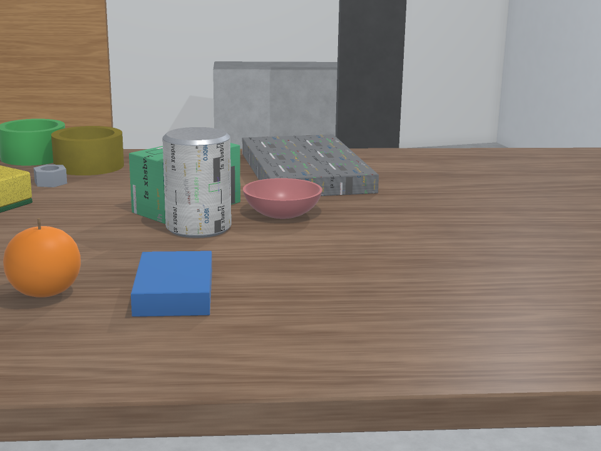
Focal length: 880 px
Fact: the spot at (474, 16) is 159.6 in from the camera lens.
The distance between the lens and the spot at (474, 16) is 159.6 in.
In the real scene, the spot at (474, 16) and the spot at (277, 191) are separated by 135 in, point to point.
